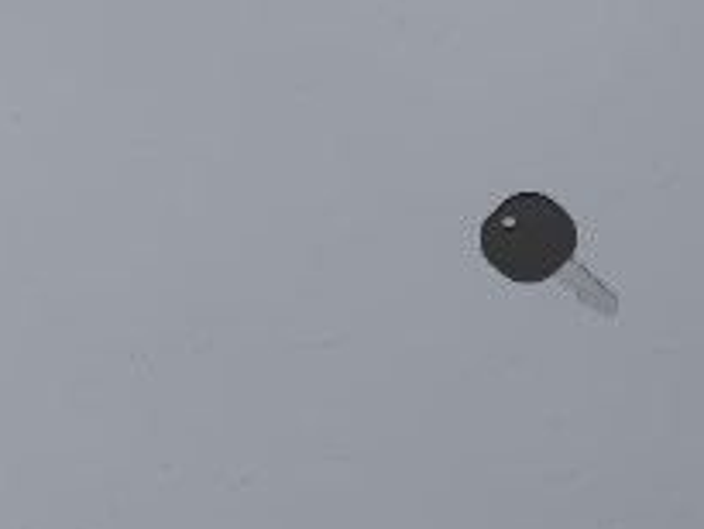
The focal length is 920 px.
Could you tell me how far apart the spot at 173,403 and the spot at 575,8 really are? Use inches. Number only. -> 6.5
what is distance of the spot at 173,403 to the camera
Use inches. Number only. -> 11.5
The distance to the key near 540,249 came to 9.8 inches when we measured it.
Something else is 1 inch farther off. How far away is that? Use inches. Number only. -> 10.8
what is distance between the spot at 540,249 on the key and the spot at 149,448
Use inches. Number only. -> 5.6
